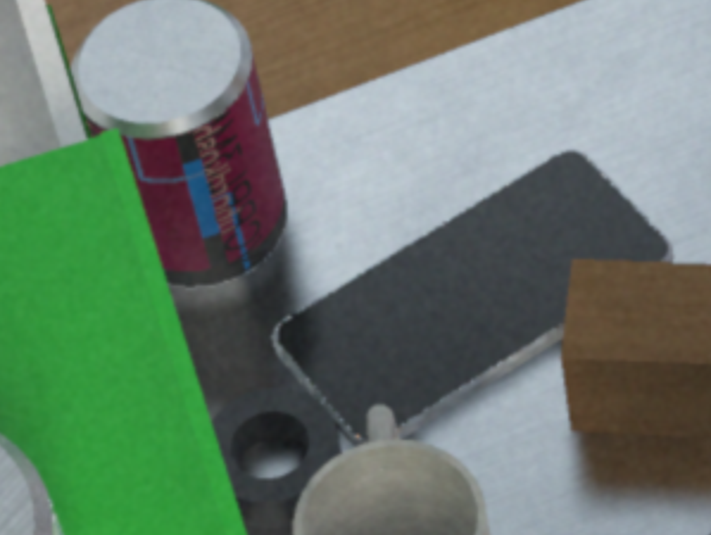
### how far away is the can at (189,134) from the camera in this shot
4.3 feet

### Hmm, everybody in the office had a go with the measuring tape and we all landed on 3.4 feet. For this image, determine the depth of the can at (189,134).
3.4 feet

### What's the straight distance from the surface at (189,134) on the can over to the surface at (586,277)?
0.4 feet

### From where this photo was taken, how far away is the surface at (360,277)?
3.6 feet

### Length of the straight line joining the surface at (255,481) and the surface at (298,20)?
2.8 feet

